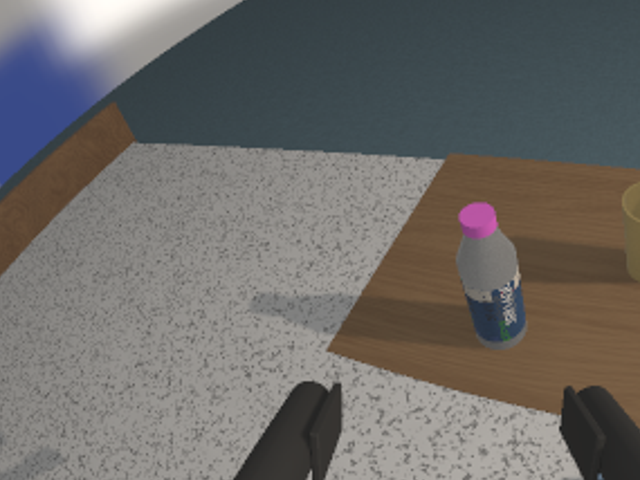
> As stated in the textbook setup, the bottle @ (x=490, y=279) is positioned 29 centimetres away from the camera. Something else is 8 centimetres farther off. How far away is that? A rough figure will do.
That comes to 37 centimetres.
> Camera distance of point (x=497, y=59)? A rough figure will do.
The camera is 164 centimetres from point (x=497, y=59).
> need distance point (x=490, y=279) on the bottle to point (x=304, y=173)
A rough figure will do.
Straight line: 36 centimetres.
